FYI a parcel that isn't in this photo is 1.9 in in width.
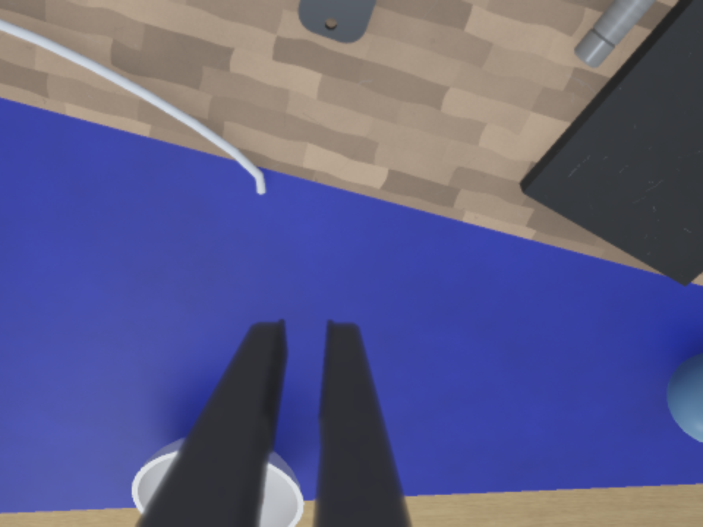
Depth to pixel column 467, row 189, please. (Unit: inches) I'd estimate 10.2 in.
